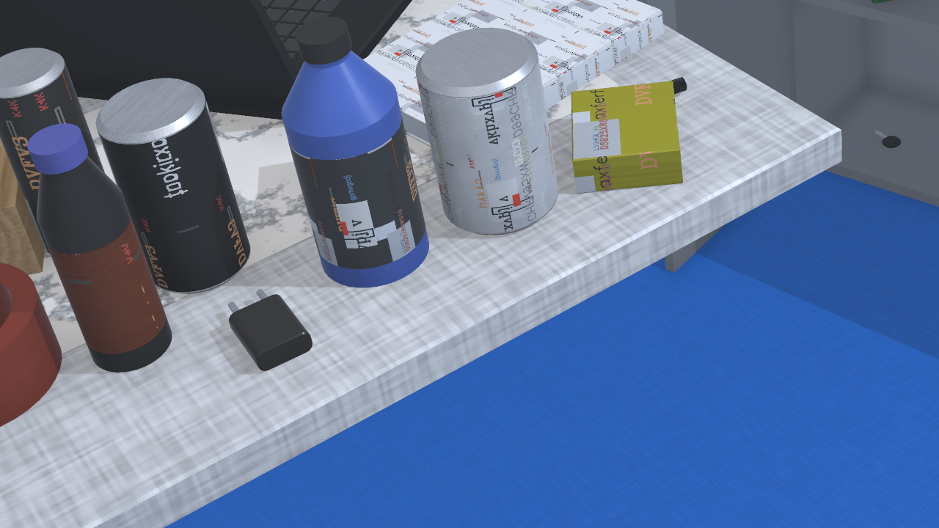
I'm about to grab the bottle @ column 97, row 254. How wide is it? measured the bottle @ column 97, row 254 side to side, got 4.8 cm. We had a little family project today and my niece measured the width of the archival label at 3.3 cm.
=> 4.8 cm
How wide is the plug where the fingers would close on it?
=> 3.5 cm
